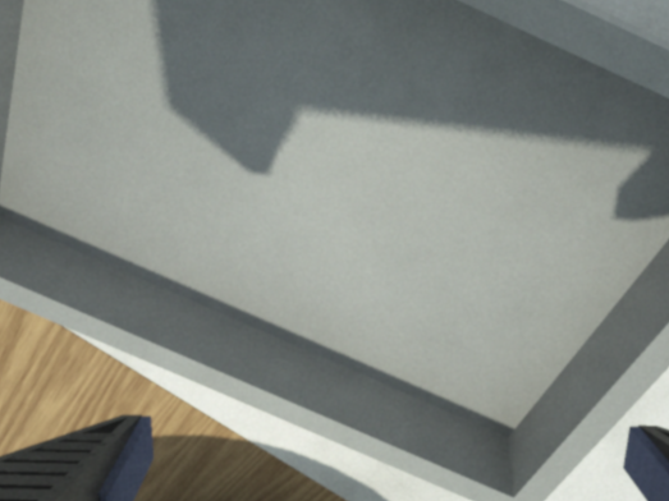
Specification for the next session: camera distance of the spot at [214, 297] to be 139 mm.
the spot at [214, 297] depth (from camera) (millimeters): 180
